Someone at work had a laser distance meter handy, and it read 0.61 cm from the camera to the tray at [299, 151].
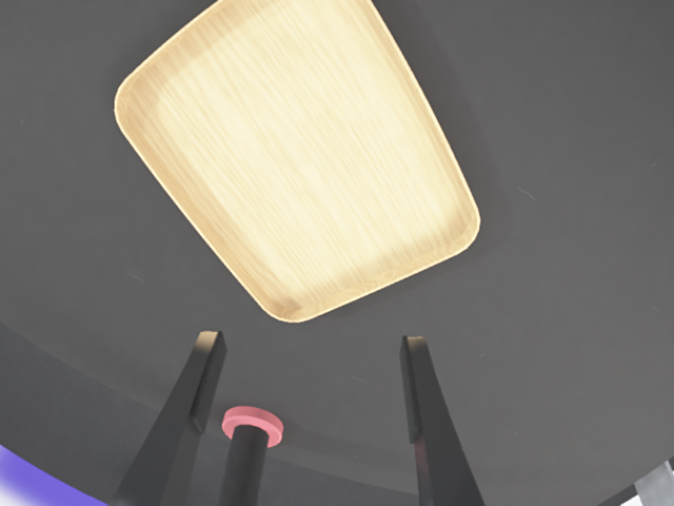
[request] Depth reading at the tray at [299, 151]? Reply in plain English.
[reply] That 0.61 cm doesn't fit this picture. I'd estimate 31.4 cm.
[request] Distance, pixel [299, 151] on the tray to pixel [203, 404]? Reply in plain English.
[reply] roughly 24.6 cm
